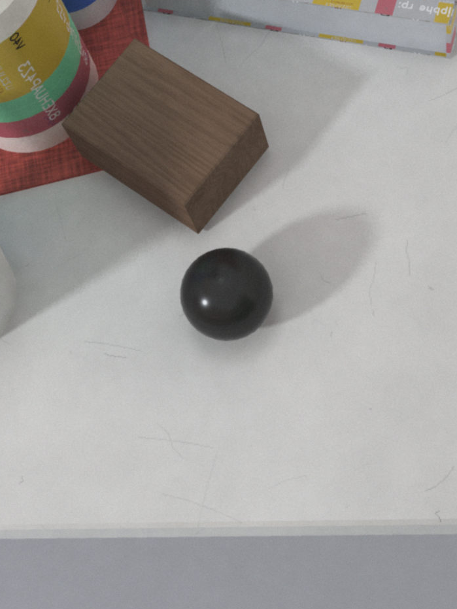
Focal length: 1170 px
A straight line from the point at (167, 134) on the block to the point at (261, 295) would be 8.7 cm long.
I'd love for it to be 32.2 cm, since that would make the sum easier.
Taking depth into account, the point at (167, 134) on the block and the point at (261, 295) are 8.7 cm apart.
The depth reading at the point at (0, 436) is 51.5 cm.
